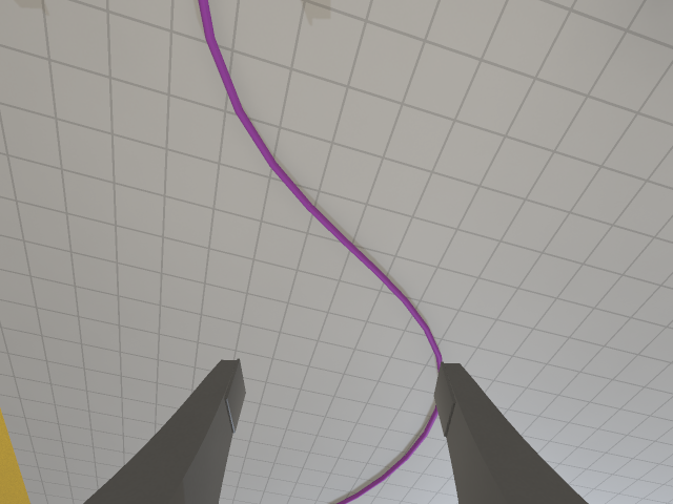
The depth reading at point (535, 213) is 15.2 cm.
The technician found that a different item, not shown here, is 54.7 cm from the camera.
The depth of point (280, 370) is 20.5 cm.
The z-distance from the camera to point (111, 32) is 12.2 cm.
